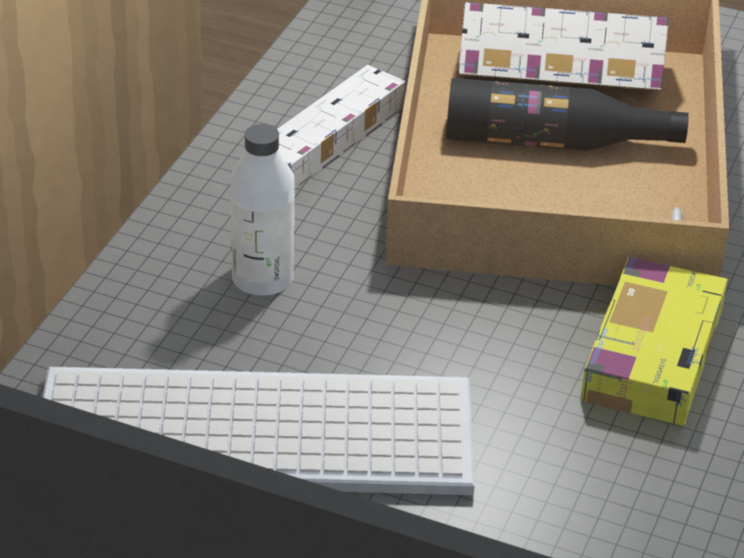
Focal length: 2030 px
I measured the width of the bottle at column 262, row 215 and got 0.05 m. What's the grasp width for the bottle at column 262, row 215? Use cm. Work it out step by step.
Real size = 5.0 cm (your figure)
No estimate is needed, so the answer is 5.0 cm.
